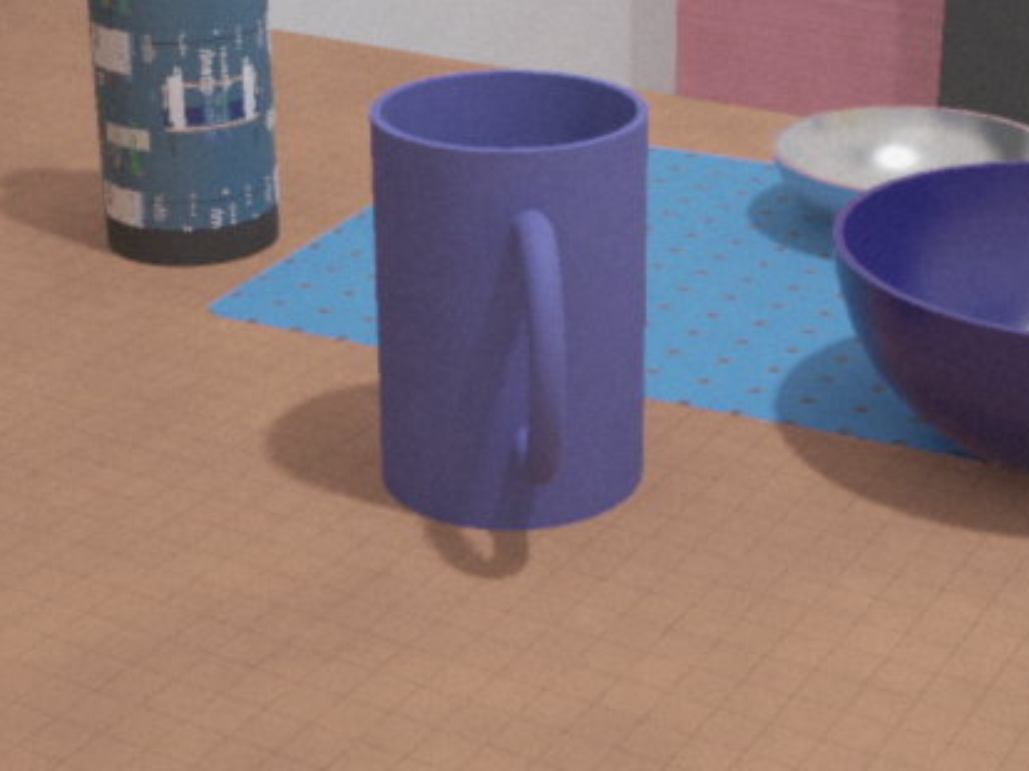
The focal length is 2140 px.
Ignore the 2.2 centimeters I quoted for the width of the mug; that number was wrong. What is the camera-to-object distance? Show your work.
Real size ≈ 7.6 cm
Edges: (376, 300), (644, 300)
Size in the image = 644 - 376 = 268 px
Distance = focal length × real size / size in the image = 2140 × 7.6 / 268 = 60.7 cm
